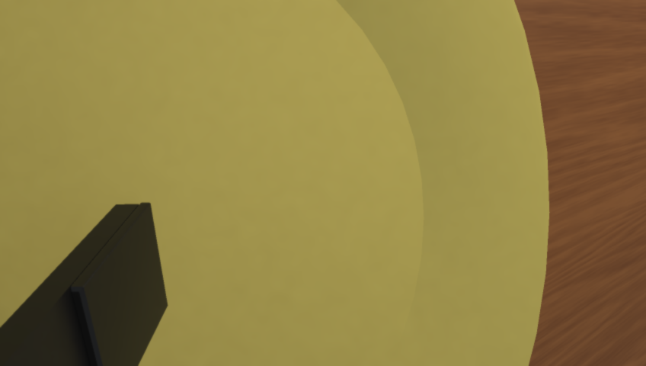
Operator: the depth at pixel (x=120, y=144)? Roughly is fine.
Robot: 4 inches
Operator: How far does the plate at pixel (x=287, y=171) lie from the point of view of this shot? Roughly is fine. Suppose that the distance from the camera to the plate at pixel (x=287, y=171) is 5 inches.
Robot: 5 inches
